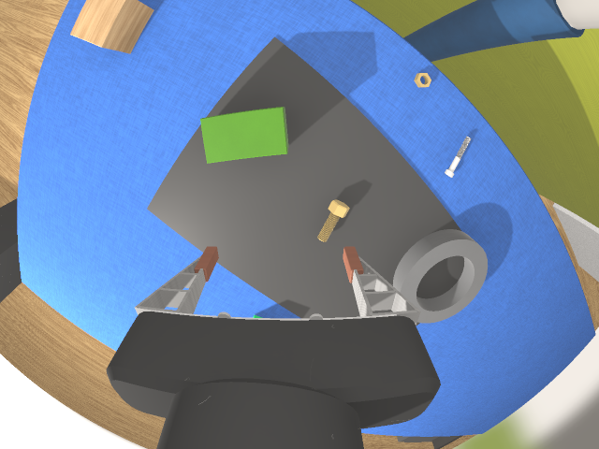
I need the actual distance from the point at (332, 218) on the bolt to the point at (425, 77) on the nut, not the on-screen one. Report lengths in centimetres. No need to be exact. 16 cm.
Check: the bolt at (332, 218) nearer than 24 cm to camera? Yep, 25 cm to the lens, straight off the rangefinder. No.
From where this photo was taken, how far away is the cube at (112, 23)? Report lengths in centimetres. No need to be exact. 14 cm.
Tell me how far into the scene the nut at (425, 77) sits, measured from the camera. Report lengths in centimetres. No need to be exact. 20 cm.
